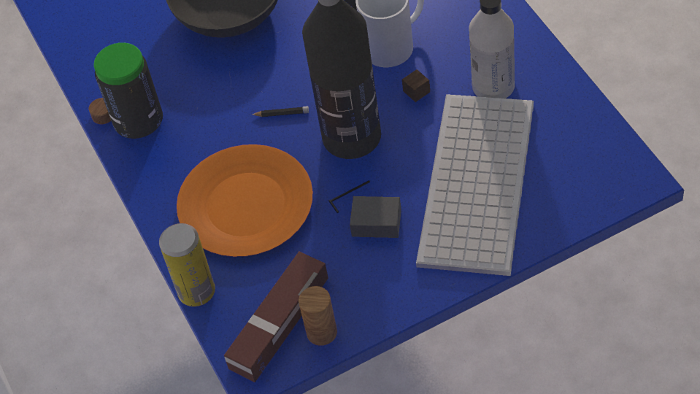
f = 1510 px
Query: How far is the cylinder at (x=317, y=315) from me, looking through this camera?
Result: Relative to the camera, the cylinder at (x=317, y=315) sits at a depth of 196 cm.
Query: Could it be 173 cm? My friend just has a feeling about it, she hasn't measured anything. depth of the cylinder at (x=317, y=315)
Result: The camera depth at the cylinder at (x=317, y=315) is 196 cm.
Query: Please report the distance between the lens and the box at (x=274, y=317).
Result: Relative to the camera, the box at (x=274, y=317) sits at a depth of 201 cm.
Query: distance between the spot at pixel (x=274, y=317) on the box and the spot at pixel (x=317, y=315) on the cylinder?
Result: The spot at pixel (x=274, y=317) on the box and the spot at pixel (x=317, y=315) on the cylinder are 8 cm apart.
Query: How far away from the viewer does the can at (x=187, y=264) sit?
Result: The camera is separated from the can at (x=187, y=264) by 199 cm.
